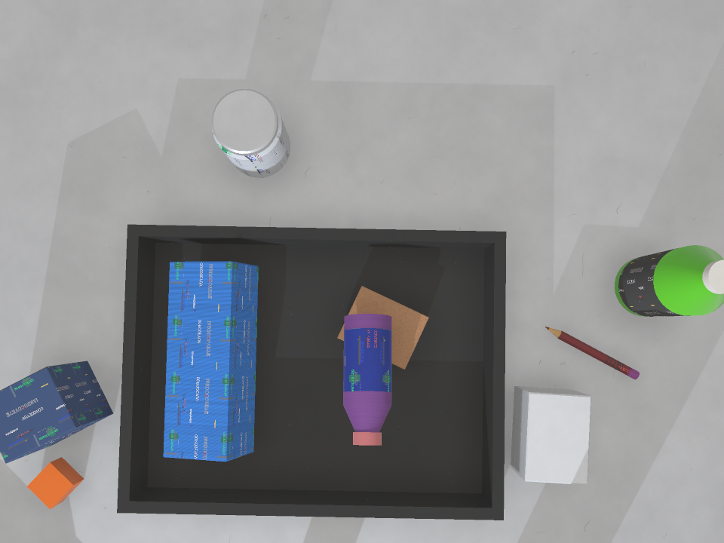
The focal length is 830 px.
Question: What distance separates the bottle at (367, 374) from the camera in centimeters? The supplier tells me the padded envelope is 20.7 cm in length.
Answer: 85.1 cm

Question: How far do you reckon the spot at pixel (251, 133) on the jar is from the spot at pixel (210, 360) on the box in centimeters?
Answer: 23.8 cm

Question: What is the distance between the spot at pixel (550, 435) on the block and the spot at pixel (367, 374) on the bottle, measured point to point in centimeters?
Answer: 19.9 cm

